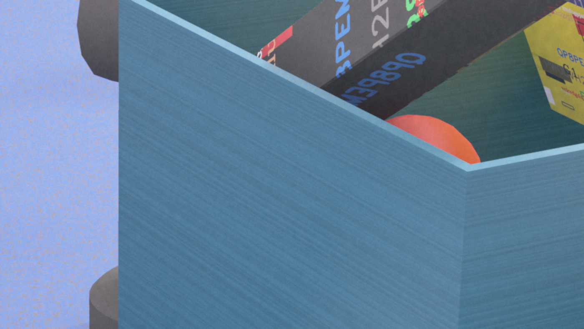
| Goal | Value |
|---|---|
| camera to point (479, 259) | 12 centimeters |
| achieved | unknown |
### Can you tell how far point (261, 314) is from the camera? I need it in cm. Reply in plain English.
Along the camera's viewing axis, point (261, 314) is 89 centimeters out.

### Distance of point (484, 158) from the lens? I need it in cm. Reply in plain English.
Seen from the camera, point (484, 158) lies at a depth of 109 centimeters.

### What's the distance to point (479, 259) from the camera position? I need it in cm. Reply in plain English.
Point (479, 259) has a depth from the camera of 76 centimeters.

